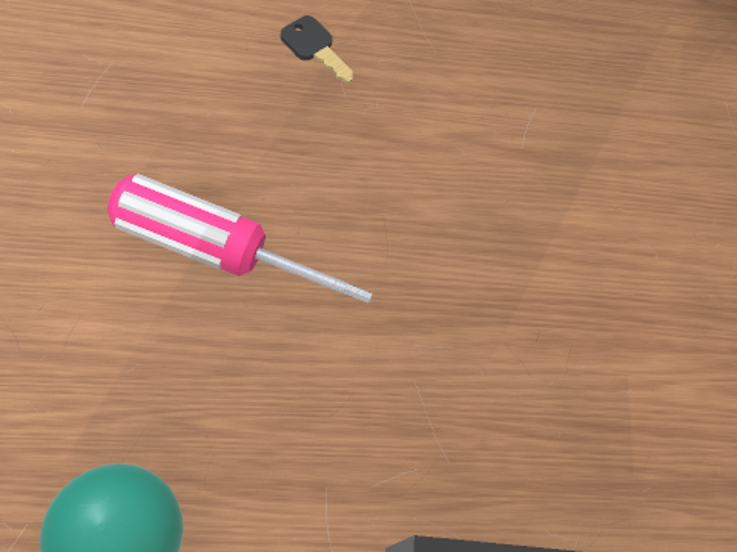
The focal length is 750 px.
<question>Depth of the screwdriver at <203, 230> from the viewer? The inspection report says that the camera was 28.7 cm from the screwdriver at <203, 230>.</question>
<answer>The depth is 28.7 cm.</answer>
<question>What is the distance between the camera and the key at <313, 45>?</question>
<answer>35.6 cm.</answer>
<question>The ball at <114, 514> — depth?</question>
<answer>The depth is 22.5 cm.</answer>
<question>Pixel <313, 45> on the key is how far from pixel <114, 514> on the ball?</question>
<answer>I get 22.8 cm.</answer>
